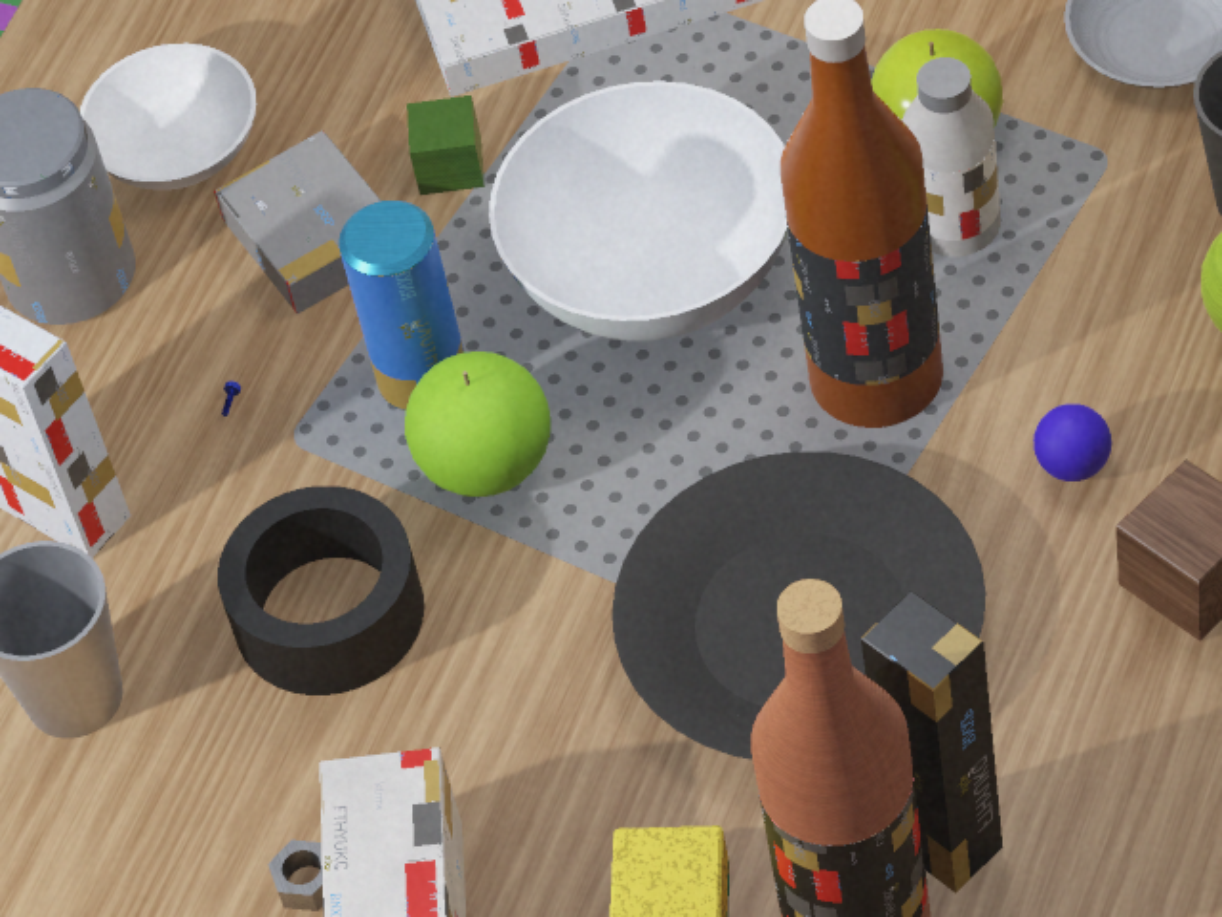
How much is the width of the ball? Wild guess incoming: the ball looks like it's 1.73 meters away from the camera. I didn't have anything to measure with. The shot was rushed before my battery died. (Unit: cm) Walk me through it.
Distance from the camera ≈ 229.9 cm
Edges: (1033, 442), (1110, 442)
Apparent size = 1110 - 1033 = 77 px
Focal length ≈ 4210 px
Actual size = distance from the camera × apparent size / focal length = 229.9 × 77 / 4210 = 4.2 cm
